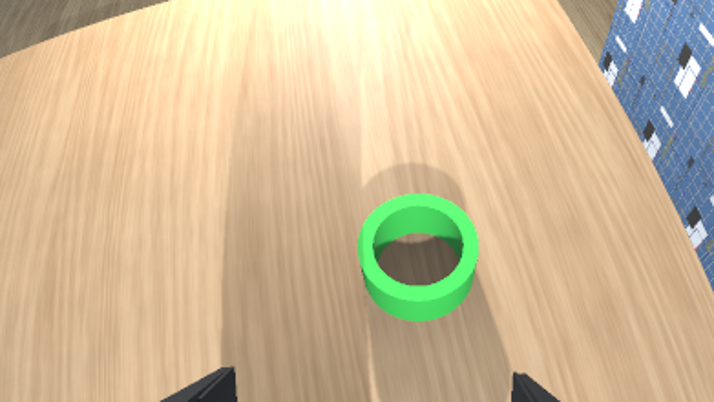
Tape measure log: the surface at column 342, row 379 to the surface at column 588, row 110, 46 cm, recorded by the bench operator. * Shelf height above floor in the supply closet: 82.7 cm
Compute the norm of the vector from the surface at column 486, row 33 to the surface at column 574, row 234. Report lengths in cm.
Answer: 34.8
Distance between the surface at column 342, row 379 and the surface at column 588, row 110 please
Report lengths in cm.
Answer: 46
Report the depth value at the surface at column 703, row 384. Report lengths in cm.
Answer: 43.9
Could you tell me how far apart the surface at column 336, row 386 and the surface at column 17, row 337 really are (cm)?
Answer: 41.3
